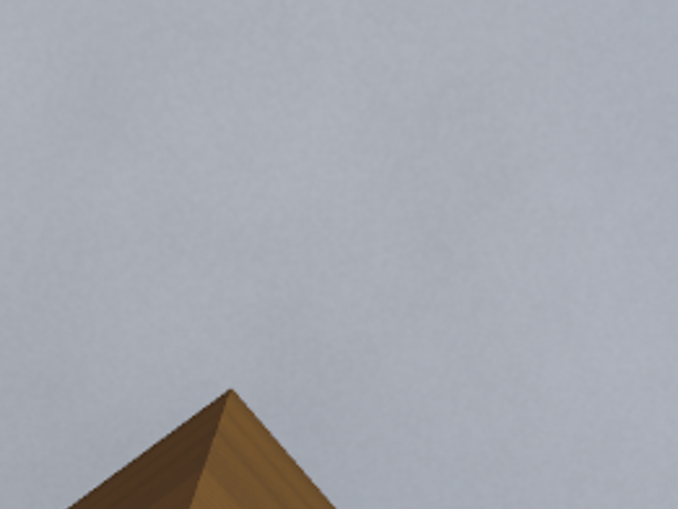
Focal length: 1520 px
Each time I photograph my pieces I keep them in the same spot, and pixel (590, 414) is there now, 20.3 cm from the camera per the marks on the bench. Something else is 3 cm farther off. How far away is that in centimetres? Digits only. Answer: 23.3
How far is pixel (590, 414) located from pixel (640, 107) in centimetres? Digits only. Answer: 4.2
